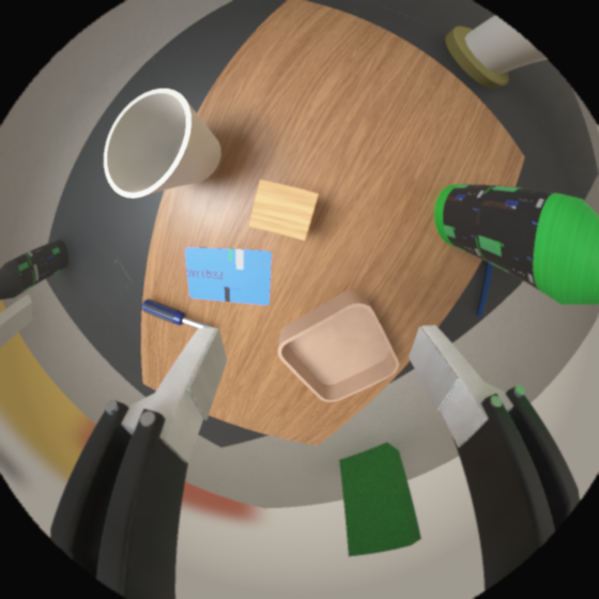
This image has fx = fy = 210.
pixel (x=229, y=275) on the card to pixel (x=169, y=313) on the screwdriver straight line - 8.1cm.
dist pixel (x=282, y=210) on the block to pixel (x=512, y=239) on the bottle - 15.1cm.
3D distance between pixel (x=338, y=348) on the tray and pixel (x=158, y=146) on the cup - 26.4cm.
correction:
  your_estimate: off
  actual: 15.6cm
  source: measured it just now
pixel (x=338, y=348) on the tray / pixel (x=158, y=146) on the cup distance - 15.6cm.
